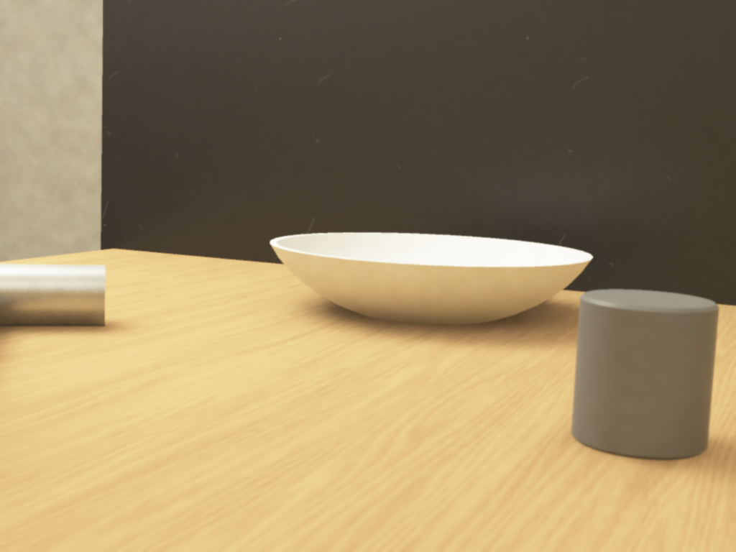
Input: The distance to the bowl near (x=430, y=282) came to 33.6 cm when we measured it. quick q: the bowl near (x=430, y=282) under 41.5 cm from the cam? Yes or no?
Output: yes
